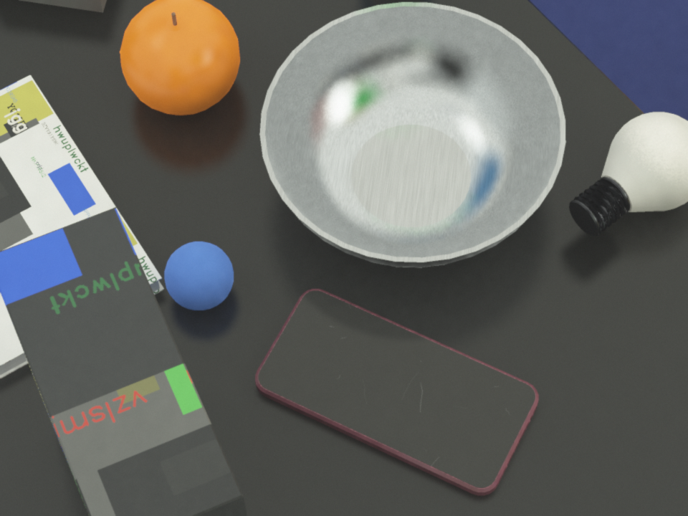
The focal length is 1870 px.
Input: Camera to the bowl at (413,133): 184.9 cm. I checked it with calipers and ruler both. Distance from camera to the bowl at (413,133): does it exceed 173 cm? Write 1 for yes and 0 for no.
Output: 1
